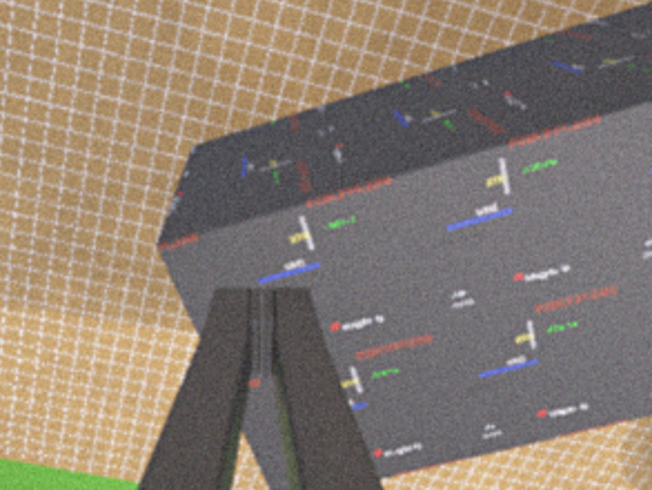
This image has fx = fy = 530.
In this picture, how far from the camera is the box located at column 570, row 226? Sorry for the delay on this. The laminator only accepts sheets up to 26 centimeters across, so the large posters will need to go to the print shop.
Around 17.4 centimeters
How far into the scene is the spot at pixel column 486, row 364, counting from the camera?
Around 19.9 centimeters
